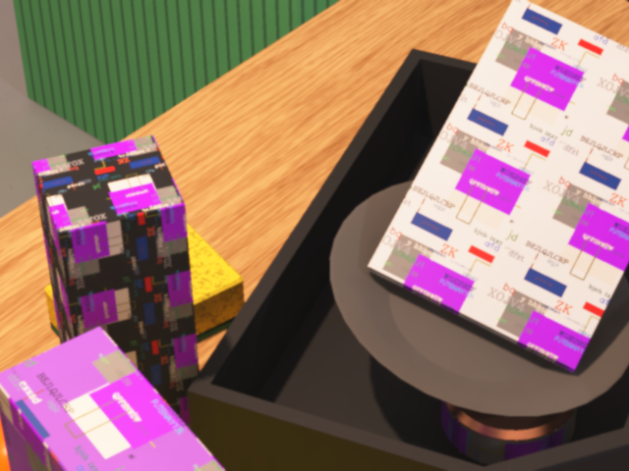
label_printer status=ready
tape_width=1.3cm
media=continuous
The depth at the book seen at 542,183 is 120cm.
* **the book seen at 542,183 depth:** 120cm
